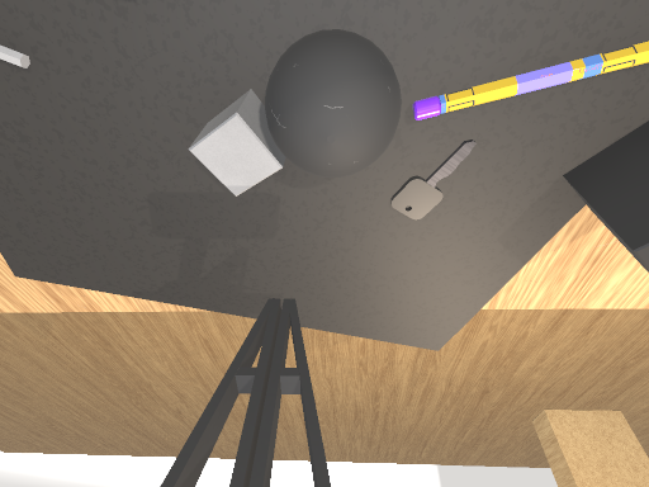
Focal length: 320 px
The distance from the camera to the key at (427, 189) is 19 centimeters.
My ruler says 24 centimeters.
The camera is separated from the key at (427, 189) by 24 centimeters.
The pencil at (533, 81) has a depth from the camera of 18 centimeters.
